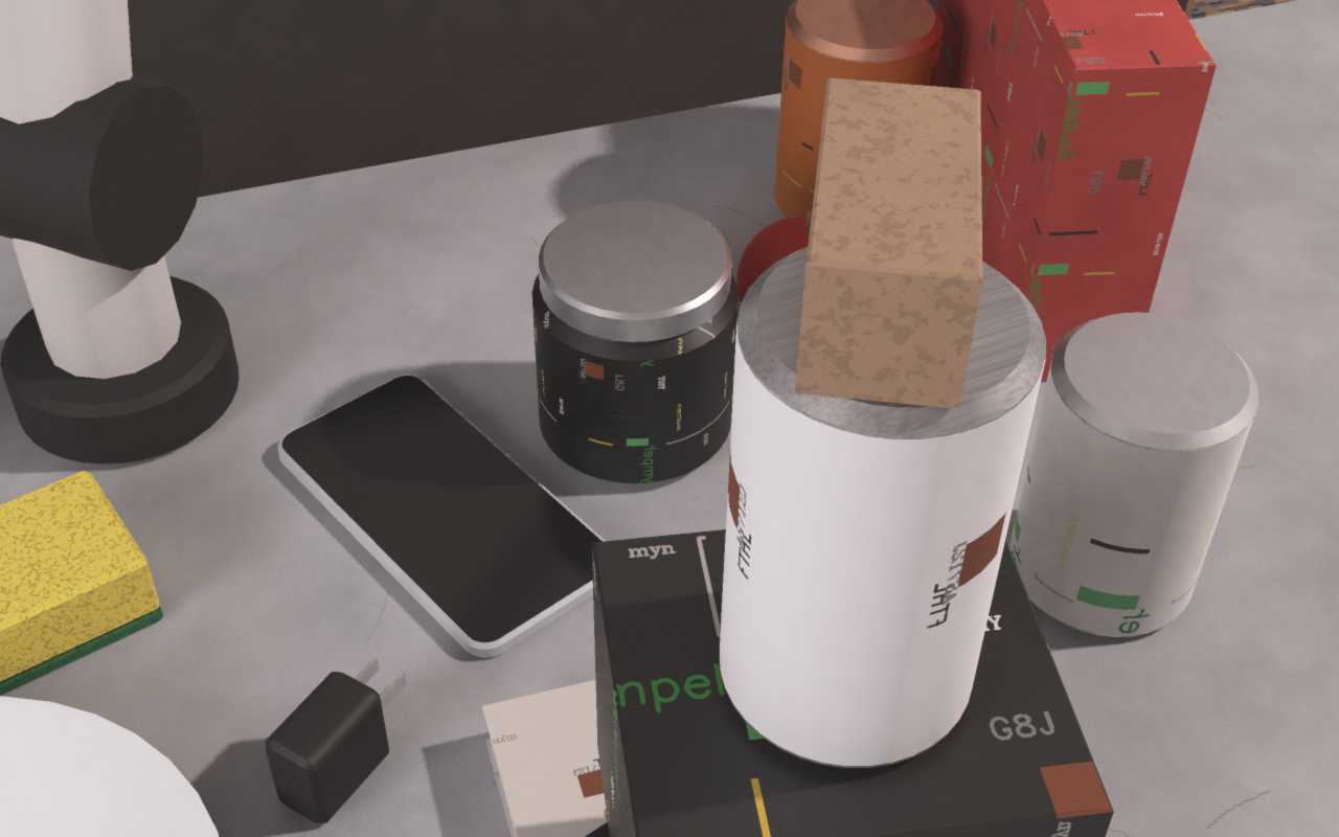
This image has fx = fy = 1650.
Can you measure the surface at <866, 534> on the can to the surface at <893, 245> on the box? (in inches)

Approximately 2.7 inches.

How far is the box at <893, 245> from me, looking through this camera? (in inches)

I'd say 12.4 inches.

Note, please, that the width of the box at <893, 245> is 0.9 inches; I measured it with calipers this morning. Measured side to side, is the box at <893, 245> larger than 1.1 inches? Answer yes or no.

no

